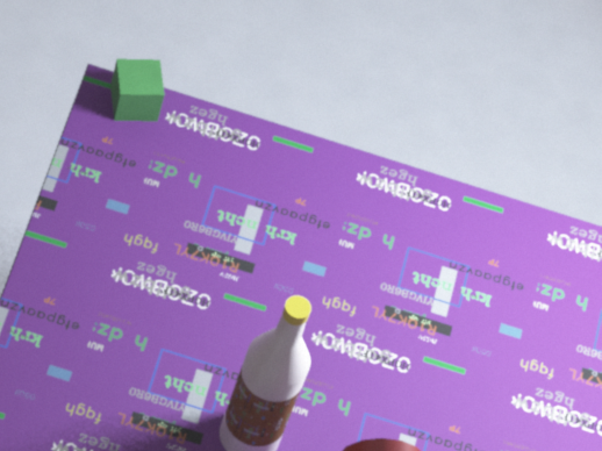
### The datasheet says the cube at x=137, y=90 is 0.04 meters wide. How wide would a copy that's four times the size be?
0.16 meters

